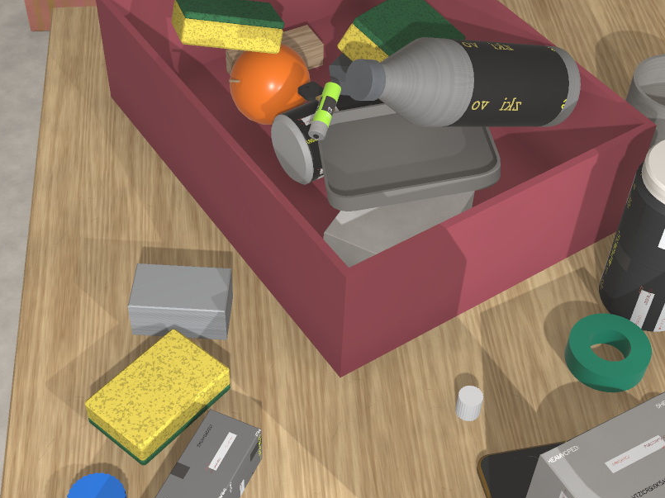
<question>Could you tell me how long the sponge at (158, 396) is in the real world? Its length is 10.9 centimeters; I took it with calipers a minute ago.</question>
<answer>10.9 centimeters</answer>
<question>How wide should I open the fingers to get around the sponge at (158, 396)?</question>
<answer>around 7.4 centimeters</answer>
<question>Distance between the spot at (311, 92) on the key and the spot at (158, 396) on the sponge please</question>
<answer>around 36.1 centimeters</answer>
